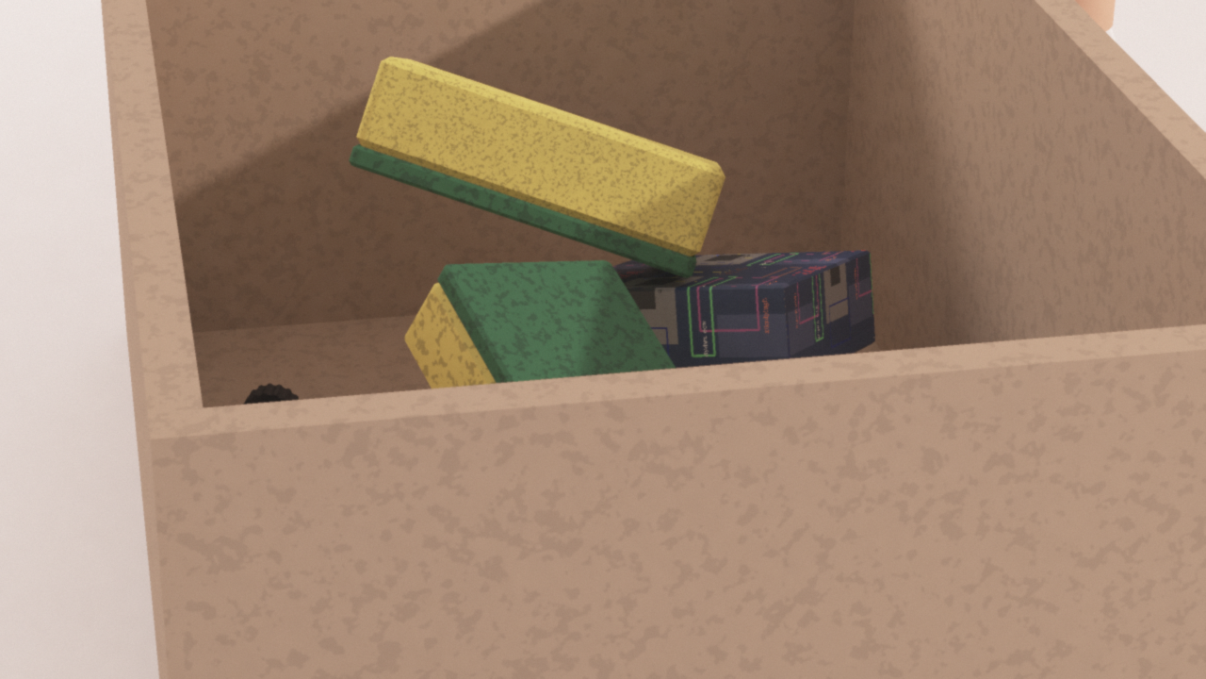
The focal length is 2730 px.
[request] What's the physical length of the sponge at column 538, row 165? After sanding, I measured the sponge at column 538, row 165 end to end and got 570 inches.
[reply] That 570 inches doesn't fit this picture. I'd estimate 3.9 inches.
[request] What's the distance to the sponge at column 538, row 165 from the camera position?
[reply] Looks like 29.7 inches.
